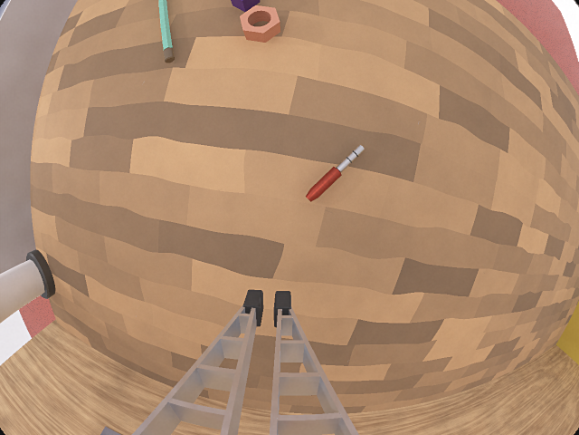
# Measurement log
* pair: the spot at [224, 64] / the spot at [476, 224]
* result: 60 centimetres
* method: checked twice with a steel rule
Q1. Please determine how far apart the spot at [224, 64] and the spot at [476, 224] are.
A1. 60 centimetres

